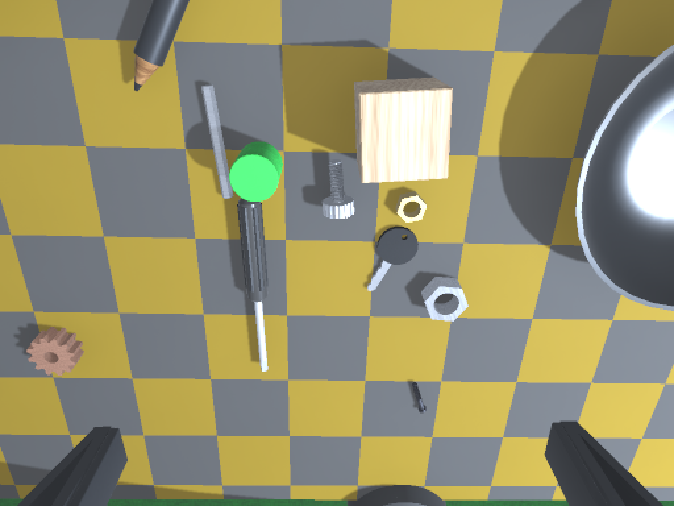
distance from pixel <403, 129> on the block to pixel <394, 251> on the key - 0.095 metres
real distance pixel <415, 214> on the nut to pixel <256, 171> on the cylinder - 0.102 metres
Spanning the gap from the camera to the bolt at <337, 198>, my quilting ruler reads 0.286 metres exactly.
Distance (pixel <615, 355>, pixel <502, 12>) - 0.256 metres
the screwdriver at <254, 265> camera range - 0.303 metres
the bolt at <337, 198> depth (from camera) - 0.286 metres
